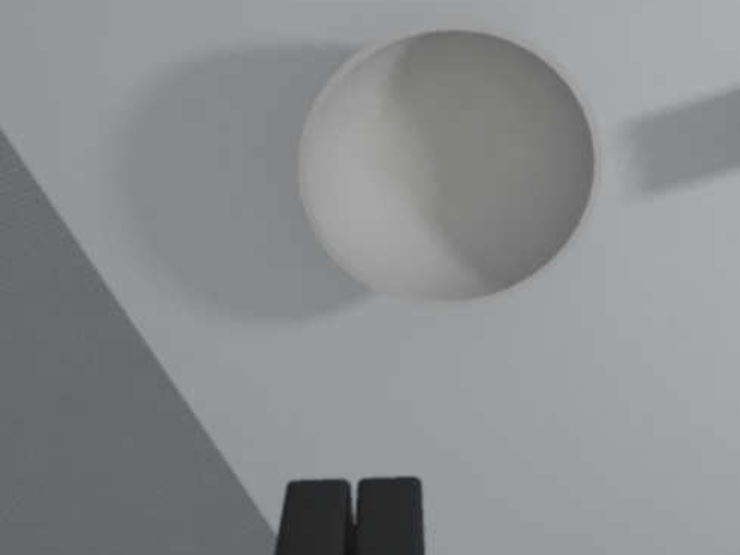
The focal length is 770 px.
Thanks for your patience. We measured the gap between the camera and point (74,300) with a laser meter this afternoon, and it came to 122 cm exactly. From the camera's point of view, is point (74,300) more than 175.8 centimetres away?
no

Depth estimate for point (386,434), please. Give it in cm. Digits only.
37.7

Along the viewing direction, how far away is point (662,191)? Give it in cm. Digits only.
31

